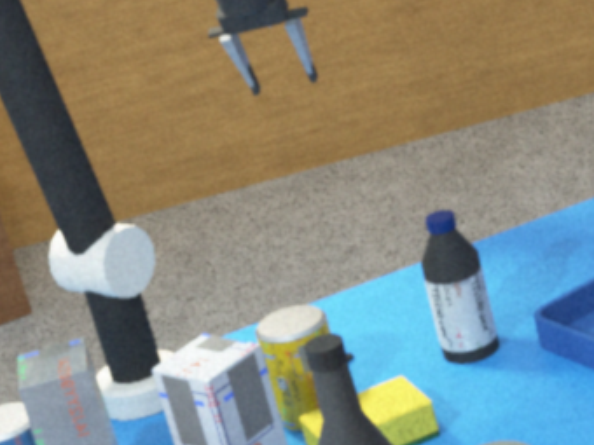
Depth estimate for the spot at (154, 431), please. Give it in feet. Approx. 7 ft
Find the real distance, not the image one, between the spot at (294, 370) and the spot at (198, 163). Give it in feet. Approx. 10 ft
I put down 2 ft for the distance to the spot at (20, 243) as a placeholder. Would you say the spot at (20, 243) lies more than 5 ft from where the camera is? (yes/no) Yes
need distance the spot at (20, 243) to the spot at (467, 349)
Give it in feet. Approx. 10 ft
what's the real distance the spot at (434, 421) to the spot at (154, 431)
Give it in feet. Approx. 1 ft
